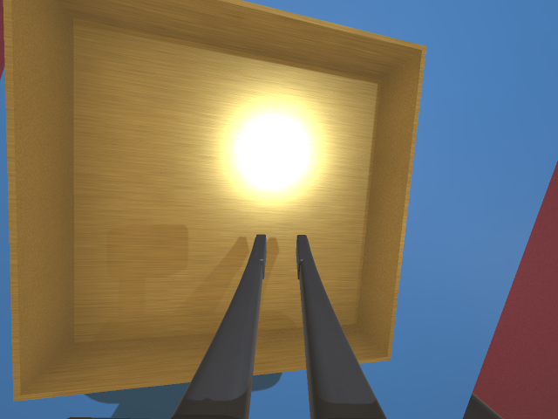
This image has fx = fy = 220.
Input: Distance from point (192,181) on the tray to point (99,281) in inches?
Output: 4.2 in
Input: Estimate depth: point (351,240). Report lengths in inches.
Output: 8.6 in
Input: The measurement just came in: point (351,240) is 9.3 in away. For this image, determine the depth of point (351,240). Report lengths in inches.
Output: 9.3 in
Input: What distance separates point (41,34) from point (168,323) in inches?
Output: 9.1 in
